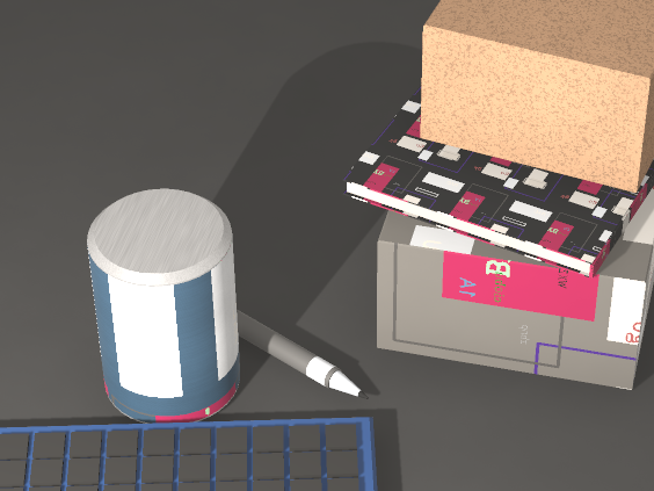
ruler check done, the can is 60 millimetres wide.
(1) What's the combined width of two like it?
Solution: That would be 120 millimetres.
